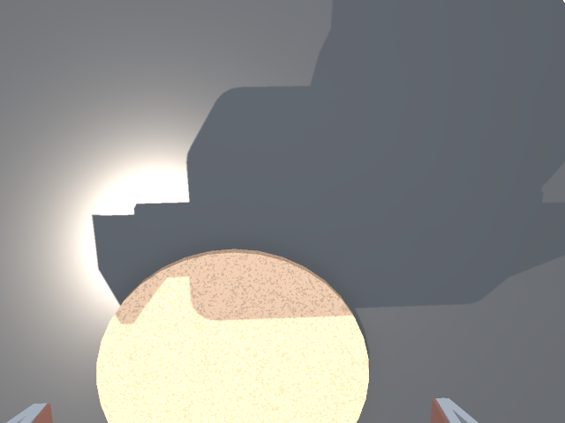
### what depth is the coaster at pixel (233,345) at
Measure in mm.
164 mm

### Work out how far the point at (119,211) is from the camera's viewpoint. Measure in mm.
154 mm

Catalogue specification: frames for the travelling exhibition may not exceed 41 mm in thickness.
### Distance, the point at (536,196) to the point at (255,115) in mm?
106 mm

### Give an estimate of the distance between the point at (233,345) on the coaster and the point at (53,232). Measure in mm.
76 mm

